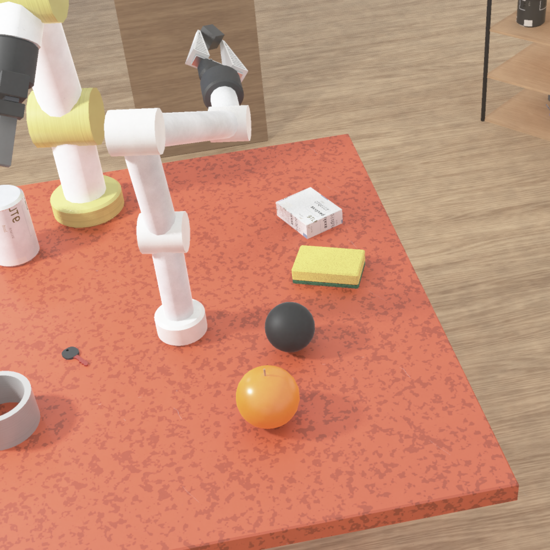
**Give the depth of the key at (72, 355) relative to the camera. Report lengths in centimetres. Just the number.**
126

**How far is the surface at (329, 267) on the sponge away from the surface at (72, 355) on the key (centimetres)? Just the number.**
38

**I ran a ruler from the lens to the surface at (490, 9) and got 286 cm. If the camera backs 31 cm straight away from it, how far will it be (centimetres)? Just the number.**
317

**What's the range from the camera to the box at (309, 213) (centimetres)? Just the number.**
153

